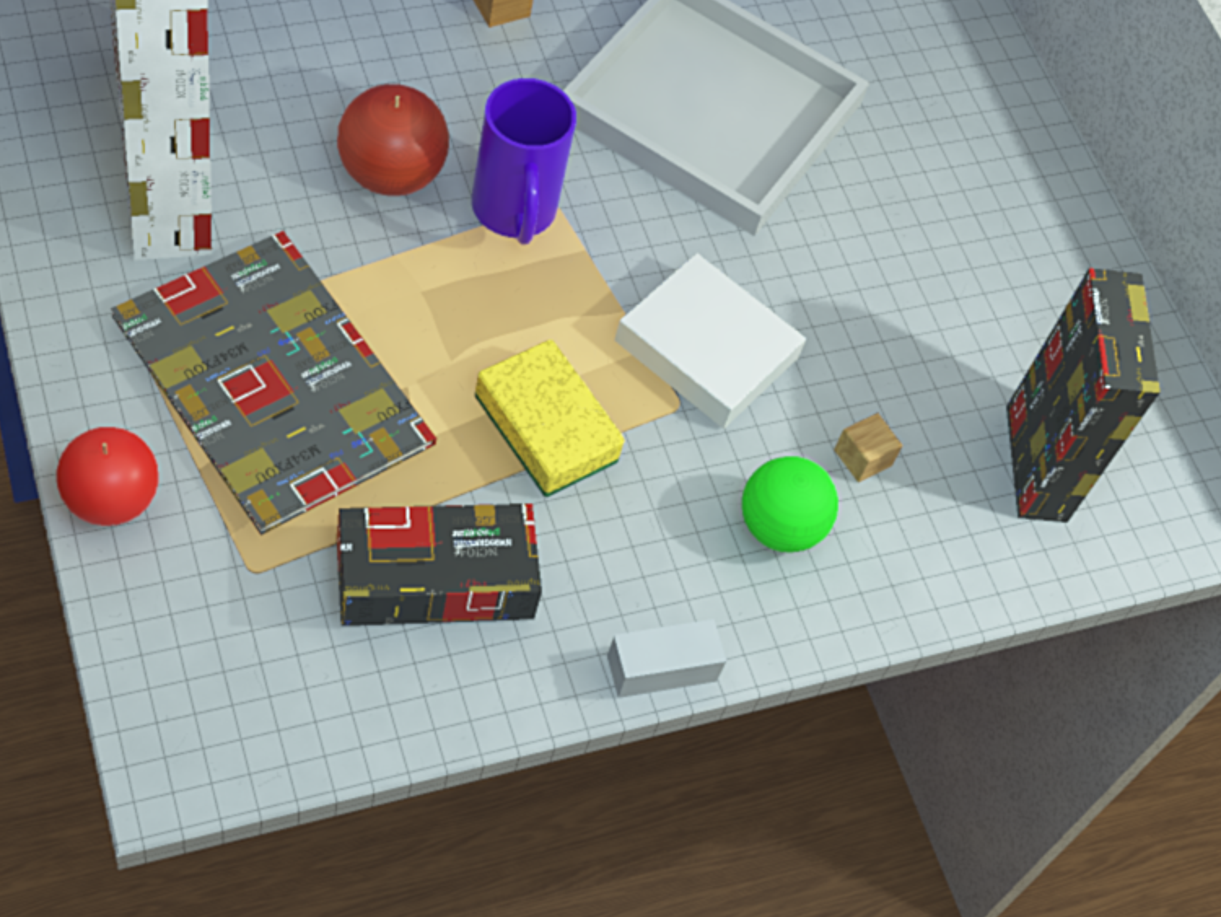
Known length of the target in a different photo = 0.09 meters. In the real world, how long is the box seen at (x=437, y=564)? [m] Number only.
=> 0.13
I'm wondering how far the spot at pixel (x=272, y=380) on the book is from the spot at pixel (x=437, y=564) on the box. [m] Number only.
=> 0.2
